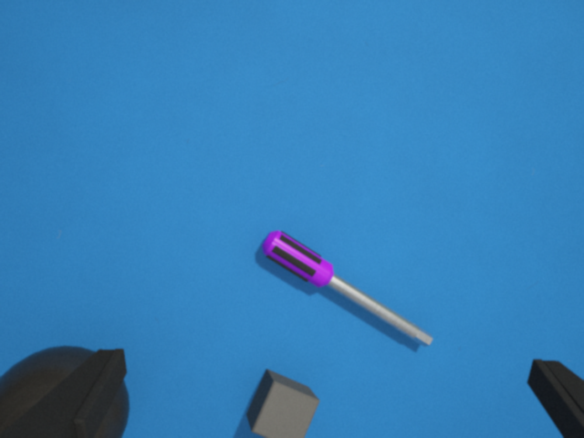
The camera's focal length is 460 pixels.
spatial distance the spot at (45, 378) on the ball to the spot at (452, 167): 23.3 cm.
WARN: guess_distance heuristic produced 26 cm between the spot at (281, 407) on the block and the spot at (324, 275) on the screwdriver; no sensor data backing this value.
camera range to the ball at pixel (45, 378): 17.7 cm.
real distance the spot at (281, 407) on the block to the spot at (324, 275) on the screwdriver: 6.7 cm.
